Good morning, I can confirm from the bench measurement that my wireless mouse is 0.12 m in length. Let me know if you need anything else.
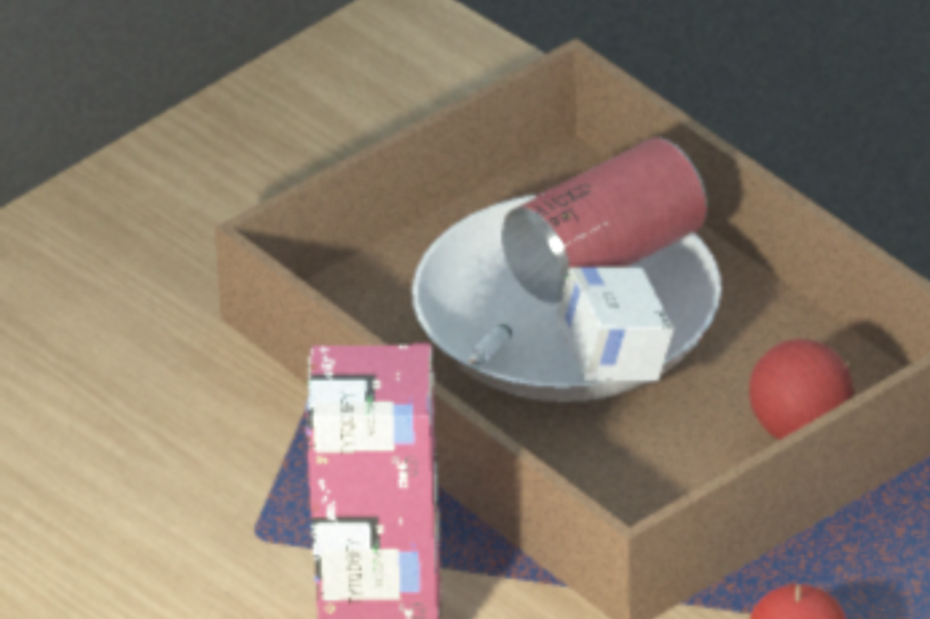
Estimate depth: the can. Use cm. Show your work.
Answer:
Real size ≈ 13.4 cm
Edges: (509, 267), (699, 173)
Size in pixels = √((699 − 509)² + (267 − 173)²) = 212 px
Focal length ≈ 6230 px
Depth = focal length × real size / size in pixels = 6230 × 13.4 / 212 = 393.8 cm
